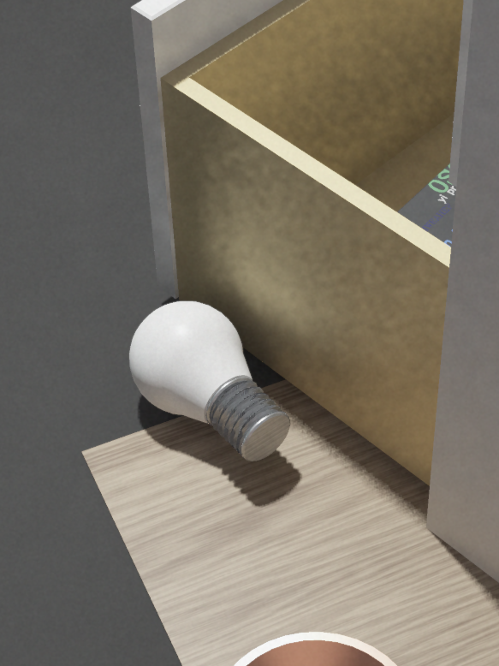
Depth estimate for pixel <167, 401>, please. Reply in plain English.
The z-distance from the camera to pixel <167, 401> is 70.3 cm.
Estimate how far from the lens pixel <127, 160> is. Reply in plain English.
The camera sees pixel <127, 160> at a depth of 84 cm.
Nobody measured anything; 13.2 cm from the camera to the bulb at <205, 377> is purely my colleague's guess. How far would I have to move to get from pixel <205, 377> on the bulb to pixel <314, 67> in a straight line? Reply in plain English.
Pixel <205, 377> on the bulb and pixel <314, 67> are 14.6 cm apart.
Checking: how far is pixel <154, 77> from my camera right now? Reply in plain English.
Seen from the camera, pixel <154, 77> lies at a depth of 66.7 cm.
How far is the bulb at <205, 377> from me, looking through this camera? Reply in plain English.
Relative to the camera, the bulb at <205, 377> sits at a depth of 69.2 cm.
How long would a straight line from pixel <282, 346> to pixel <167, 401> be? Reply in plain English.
Straight-line distance, pixel <282, 346> to pixel <167, 401>: 5.5 cm.
